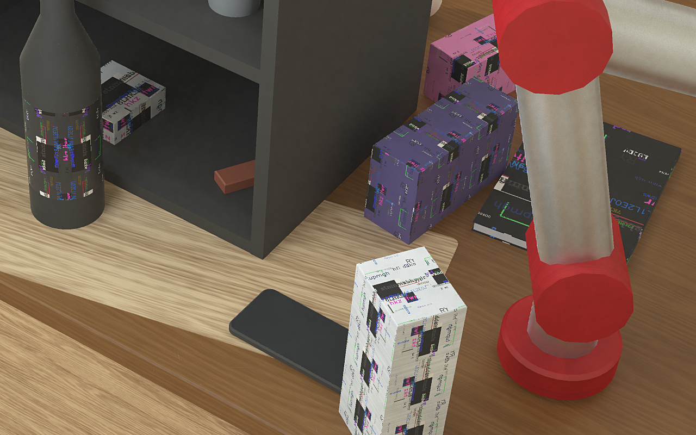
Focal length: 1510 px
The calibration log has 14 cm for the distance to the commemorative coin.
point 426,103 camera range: 175 cm
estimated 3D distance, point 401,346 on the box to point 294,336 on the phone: 23 cm
